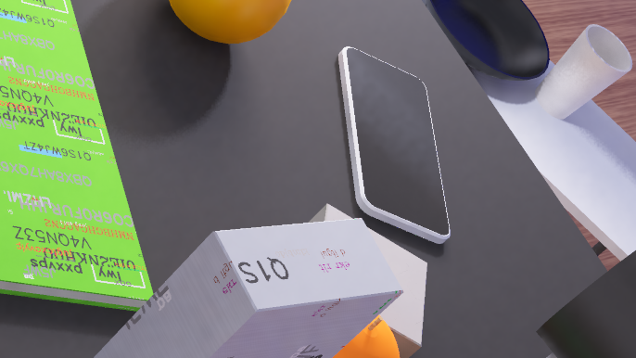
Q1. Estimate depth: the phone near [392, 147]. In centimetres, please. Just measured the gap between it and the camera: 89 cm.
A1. 89 cm

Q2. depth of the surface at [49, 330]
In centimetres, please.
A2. About 69.2 cm

